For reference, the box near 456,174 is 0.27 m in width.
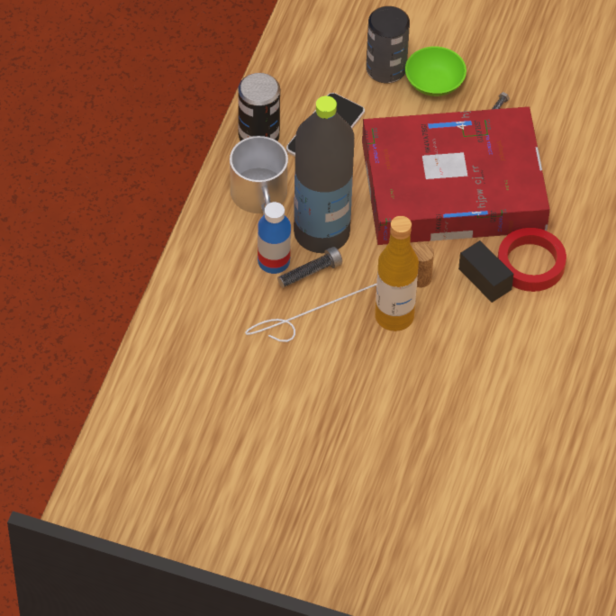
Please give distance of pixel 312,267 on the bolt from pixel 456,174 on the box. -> 0.27 m
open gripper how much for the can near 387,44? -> 0.06 m
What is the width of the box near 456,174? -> 0.27 m
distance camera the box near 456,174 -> 4.4 m
